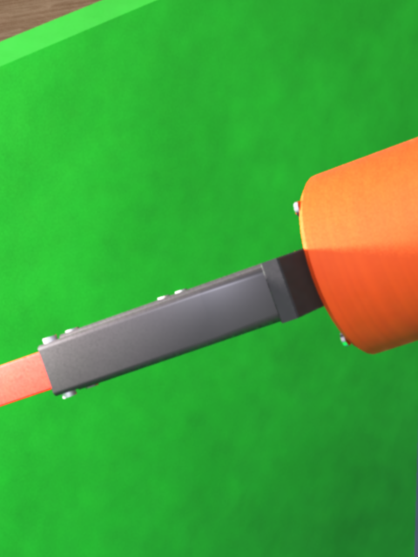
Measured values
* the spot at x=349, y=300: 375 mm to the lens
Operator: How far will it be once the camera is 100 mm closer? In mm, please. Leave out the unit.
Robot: 275
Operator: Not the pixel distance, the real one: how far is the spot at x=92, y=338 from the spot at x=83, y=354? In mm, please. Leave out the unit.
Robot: 5
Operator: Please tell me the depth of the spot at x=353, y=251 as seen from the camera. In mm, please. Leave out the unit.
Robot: 372
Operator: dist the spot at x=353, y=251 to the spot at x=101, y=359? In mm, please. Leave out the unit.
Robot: 61
